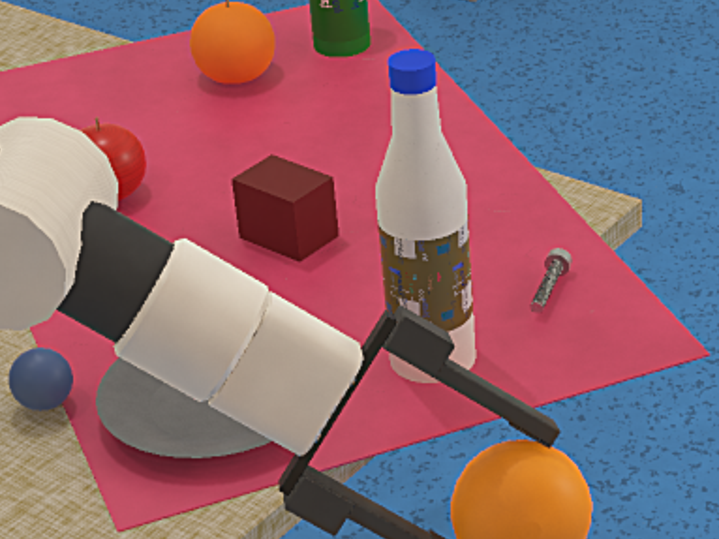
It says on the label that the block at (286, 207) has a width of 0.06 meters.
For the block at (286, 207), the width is 0.06 meters.
